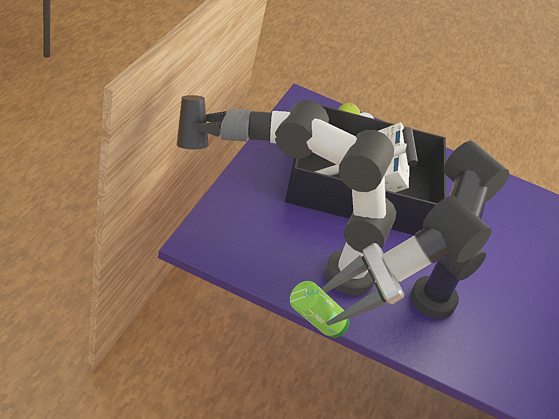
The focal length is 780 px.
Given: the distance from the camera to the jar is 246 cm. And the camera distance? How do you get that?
Depth: about 246.0 cm, as given
Answer: 246.0 cm
